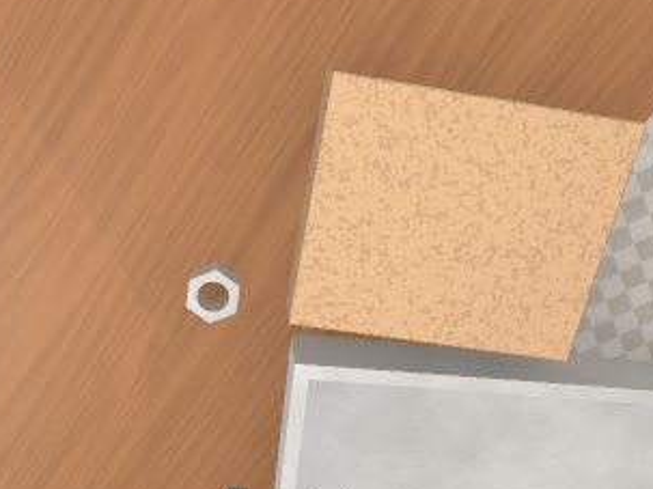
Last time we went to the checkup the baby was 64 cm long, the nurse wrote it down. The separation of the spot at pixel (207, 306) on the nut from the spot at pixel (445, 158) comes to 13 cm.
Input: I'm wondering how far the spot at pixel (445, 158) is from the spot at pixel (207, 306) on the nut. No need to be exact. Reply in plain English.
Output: 13 cm, as you mentioned.
